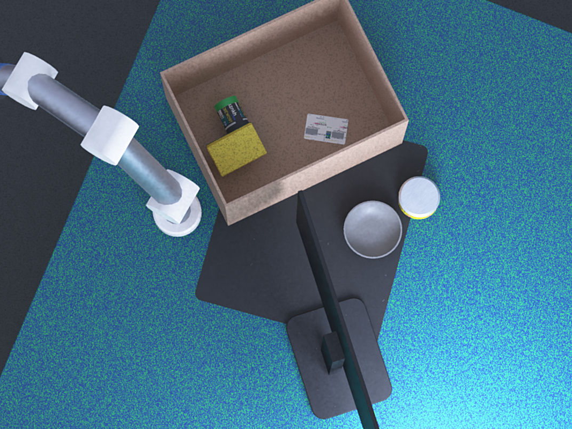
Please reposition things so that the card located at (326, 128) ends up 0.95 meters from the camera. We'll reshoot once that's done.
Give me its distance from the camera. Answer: 4.16 meters
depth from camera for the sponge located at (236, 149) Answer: 4.07 meters
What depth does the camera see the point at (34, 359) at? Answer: 4.08 meters
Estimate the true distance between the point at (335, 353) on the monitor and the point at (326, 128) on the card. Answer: 0.57 meters
